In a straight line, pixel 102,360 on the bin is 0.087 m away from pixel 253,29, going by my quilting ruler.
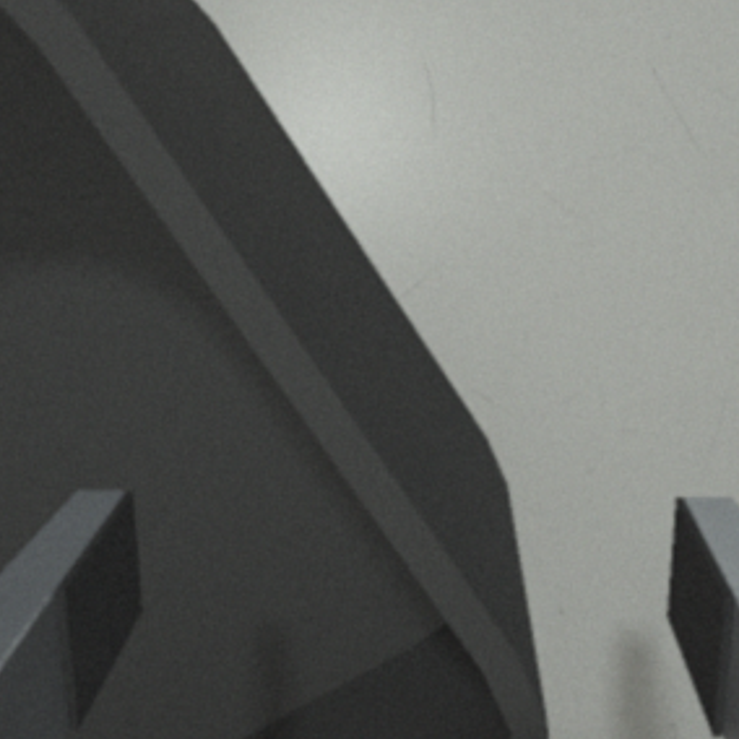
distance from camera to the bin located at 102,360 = 0.222 m.
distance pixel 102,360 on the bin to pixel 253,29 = 0.087 m.
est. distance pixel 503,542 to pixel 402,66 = 0.105 m.
